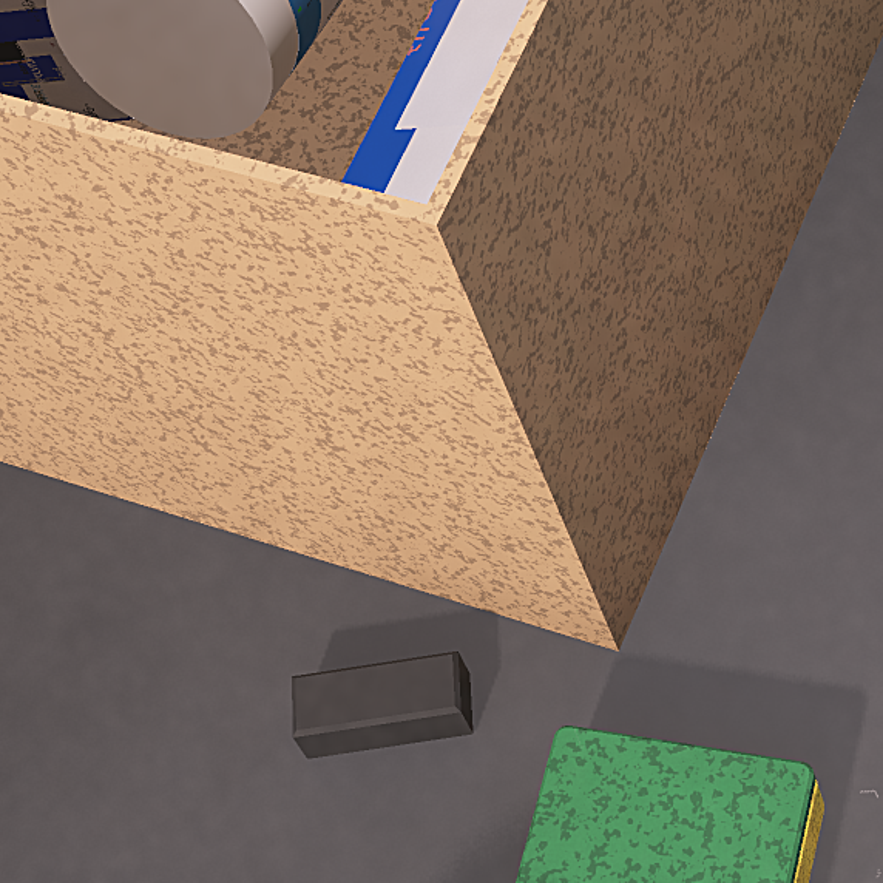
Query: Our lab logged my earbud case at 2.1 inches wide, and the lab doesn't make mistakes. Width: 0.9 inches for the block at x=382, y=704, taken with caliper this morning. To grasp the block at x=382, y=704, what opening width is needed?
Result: 0.9 inches.
